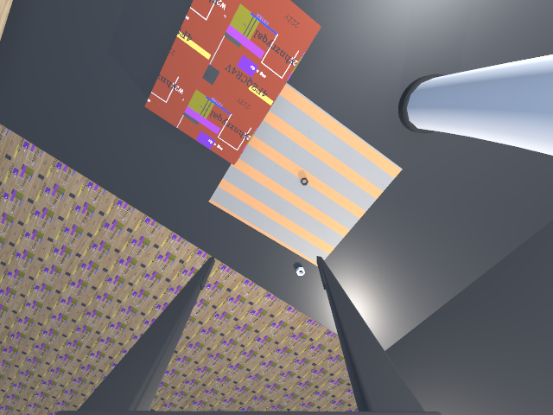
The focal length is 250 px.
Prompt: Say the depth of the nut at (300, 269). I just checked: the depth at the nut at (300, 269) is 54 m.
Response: 54 m can't be right. It looks like about 53.5 centimeters.

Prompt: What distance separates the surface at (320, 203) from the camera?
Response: 49 centimeters

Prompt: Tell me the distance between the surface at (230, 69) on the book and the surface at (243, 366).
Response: 200.5 centimeters

